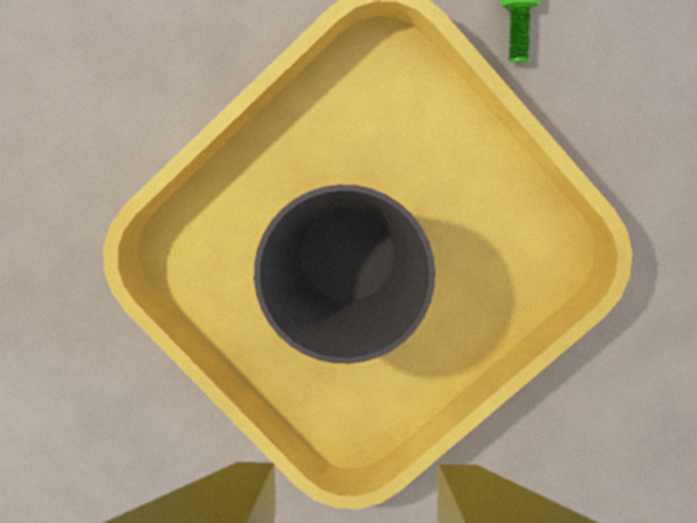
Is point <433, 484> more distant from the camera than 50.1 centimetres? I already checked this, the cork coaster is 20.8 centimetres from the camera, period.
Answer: No.
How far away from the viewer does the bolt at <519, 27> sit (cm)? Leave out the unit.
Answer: 37.7
